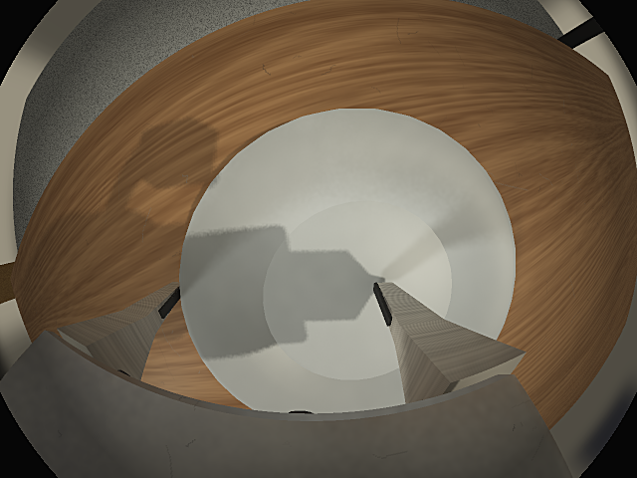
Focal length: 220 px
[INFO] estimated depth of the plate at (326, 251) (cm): 9.2
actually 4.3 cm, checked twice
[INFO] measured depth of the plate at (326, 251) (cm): 4.3
